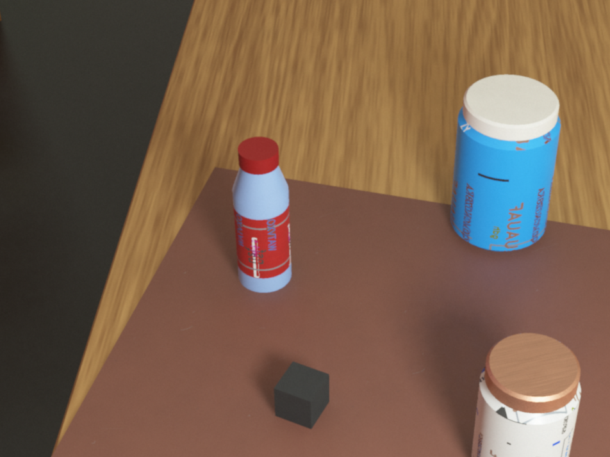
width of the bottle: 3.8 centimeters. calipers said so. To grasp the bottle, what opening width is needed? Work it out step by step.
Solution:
Physical size ≈ 3.8 cm (from the question)
Answer: 3.8 cm
